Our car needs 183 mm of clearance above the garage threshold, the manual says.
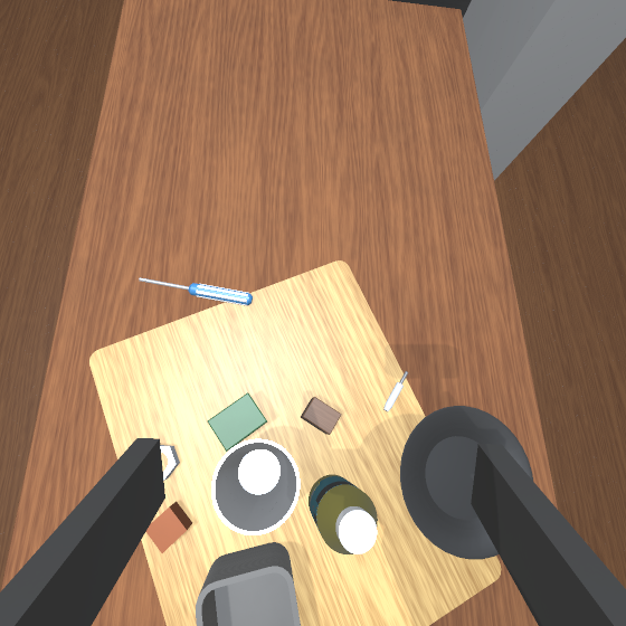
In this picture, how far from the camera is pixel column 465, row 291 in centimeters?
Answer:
48.2
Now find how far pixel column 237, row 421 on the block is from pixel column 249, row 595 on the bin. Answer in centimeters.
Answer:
17
